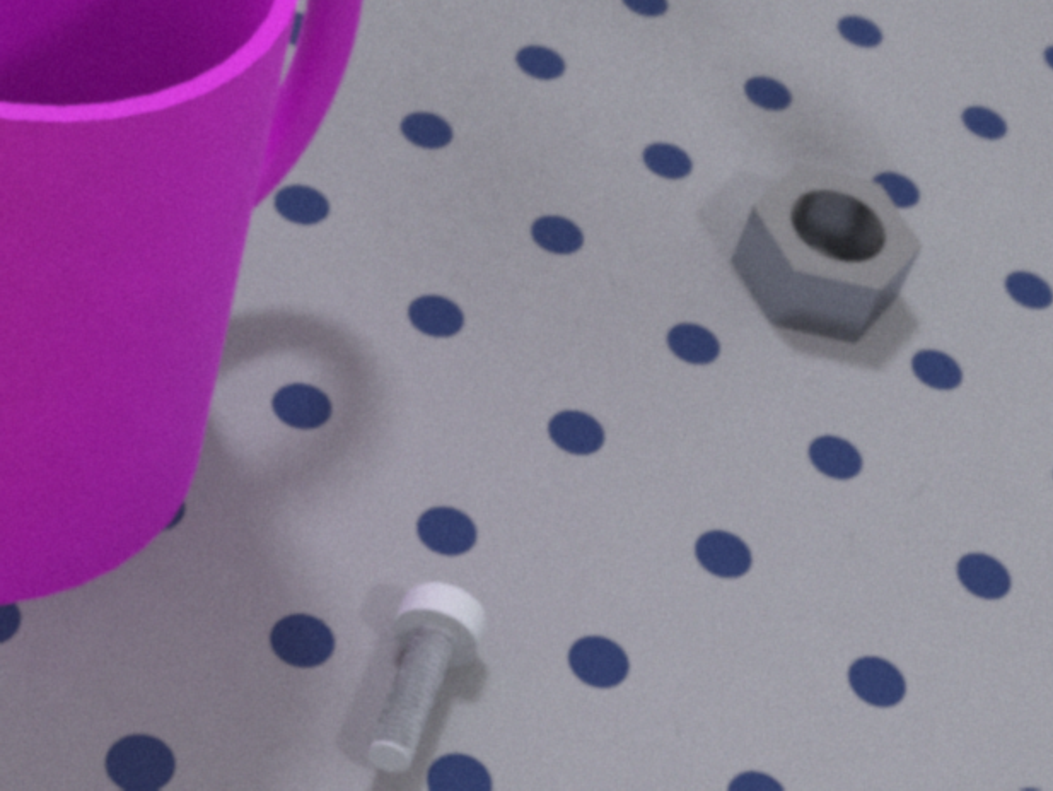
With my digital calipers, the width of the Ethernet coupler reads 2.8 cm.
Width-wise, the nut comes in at 3.5 cm.
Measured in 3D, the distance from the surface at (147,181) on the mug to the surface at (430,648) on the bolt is 10.7 cm.
